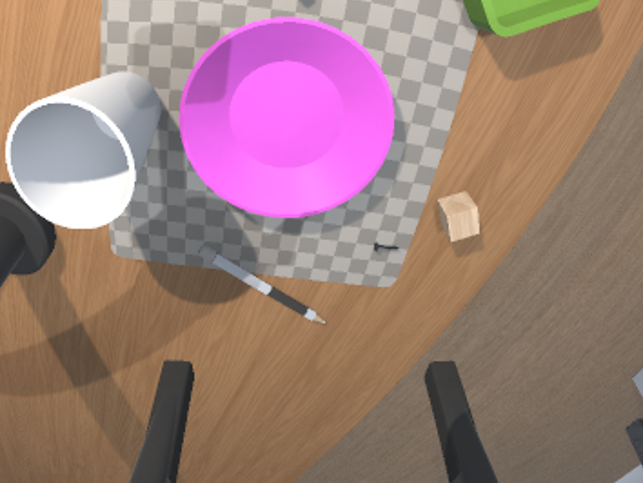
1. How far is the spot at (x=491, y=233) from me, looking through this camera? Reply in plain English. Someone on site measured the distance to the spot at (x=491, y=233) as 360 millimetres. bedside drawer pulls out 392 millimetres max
The spot at (x=491, y=233) is at a depth of 360 millimetres.
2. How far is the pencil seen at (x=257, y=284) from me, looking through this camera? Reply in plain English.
The z-distance from the camera to the pencil seen at (x=257, y=284) is 360 millimetres.
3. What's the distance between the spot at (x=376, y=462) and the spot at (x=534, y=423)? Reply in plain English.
The Euclidean distance from the spot at (x=376, y=462) to the spot at (x=534, y=423) measures 907 millimetres.
